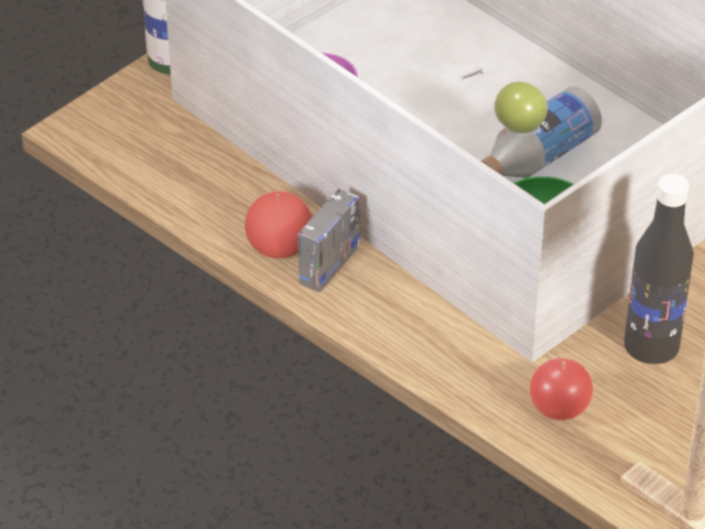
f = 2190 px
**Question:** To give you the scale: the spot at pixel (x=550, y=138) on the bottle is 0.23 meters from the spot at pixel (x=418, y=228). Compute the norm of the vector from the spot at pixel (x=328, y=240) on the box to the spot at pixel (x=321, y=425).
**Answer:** 0.79 meters

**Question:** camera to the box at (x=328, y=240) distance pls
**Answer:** 2.36 meters

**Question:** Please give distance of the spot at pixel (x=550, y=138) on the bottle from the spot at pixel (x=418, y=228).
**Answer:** 0.23 meters

